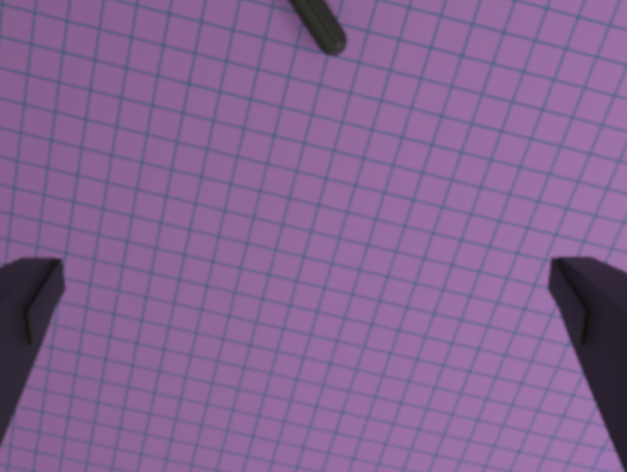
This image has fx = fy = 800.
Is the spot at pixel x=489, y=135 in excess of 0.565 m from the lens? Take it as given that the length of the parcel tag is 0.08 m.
No
